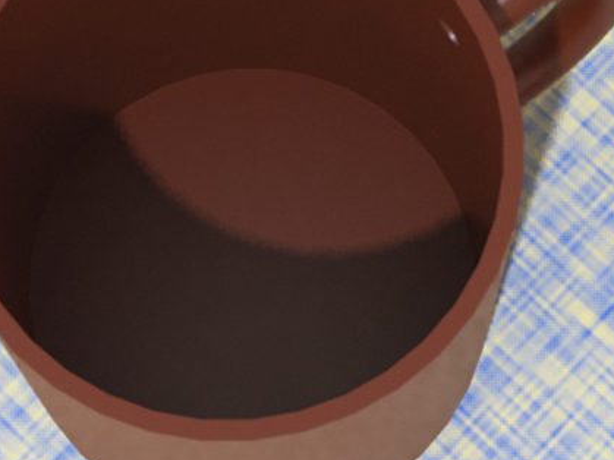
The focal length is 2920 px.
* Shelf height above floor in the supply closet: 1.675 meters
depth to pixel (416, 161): 0.524 meters
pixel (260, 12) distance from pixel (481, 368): 0.078 meters
